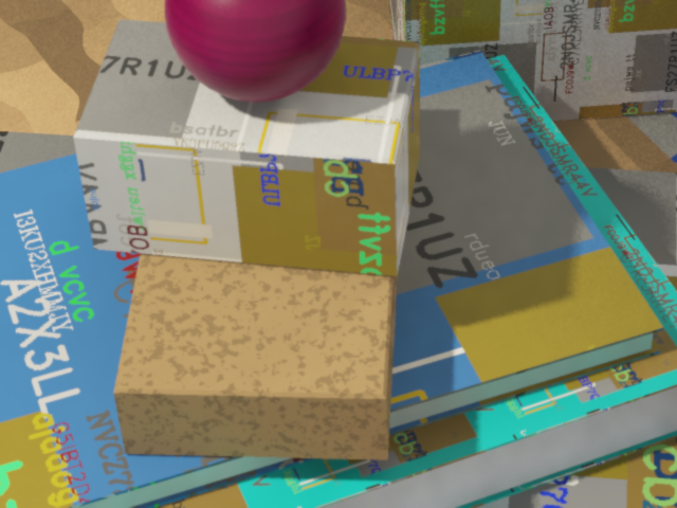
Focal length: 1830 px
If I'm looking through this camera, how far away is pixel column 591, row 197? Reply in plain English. In camera coordinates, pixel column 591, row 197 has a depth of 52.2 cm.
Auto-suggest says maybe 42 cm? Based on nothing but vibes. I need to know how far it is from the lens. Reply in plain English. The camera is separated from pixel column 591, row 197 by 52.2 cm.
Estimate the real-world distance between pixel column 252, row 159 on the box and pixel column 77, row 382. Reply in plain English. Measured point to point, pixel column 252, row 159 on the box and pixel column 77, row 382 are 7.9 cm apart.
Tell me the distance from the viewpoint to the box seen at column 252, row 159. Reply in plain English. The camera sees the box seen at column 252, row 159 at a depth of 43.3 cm.
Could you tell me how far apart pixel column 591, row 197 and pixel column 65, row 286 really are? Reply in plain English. Pixel column 591, row 197 and pixel column 65, row 286 are 15.1 cm apart.
